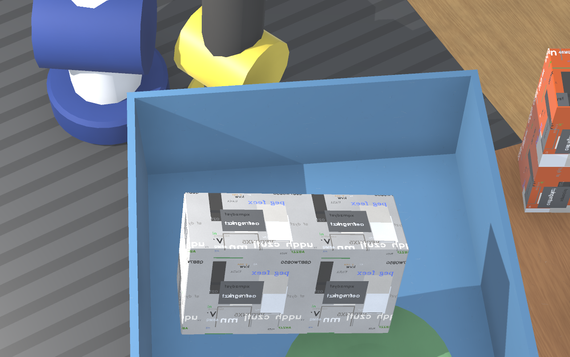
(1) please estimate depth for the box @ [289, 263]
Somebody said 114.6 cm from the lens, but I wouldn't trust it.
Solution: 91.6 cm
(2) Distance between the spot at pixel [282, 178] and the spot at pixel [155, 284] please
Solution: 15.6 cm
